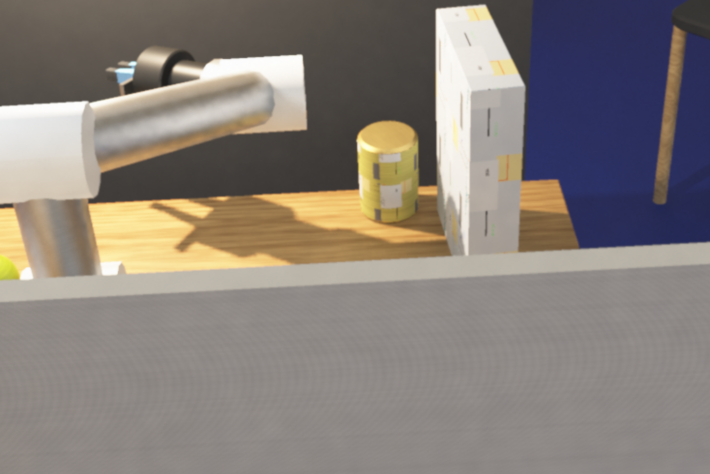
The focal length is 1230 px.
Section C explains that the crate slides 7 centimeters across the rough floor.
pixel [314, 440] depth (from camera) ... 76.6 centimeters
